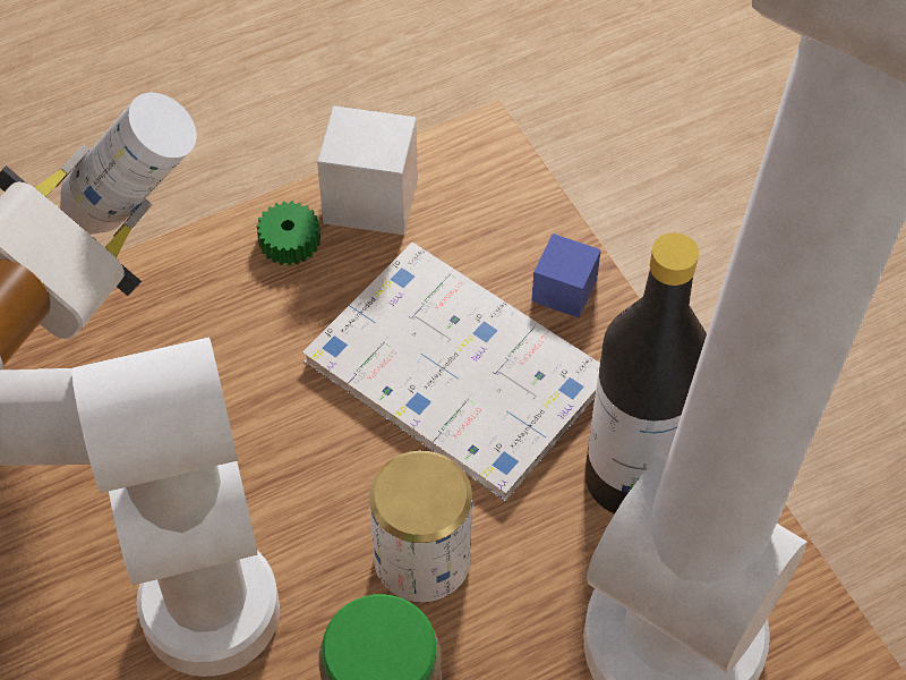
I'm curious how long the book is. Approximately 0.7 ft.
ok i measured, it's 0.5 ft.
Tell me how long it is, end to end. 0.5 ft.
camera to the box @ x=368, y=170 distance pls Approximately 3.3 ft.
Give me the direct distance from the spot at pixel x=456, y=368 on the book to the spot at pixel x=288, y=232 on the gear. Approximately 0.5 ft.
